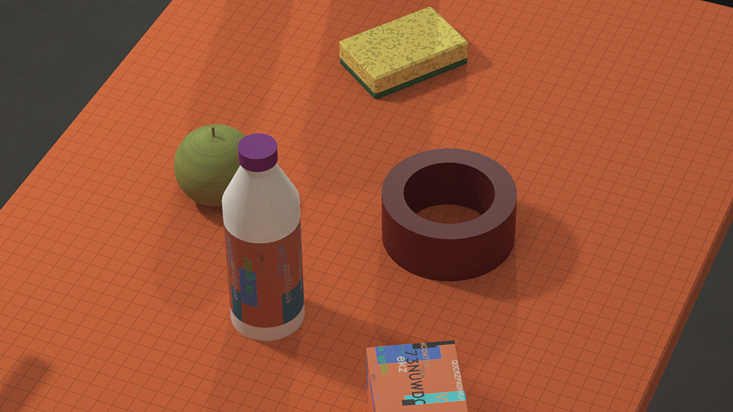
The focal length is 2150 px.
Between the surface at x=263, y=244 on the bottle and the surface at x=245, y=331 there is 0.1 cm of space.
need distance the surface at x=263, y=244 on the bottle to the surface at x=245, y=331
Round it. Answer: About 0.1 m, going by the photo. Is 0.1 cm a typo?
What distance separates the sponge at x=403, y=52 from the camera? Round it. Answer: 2 m.
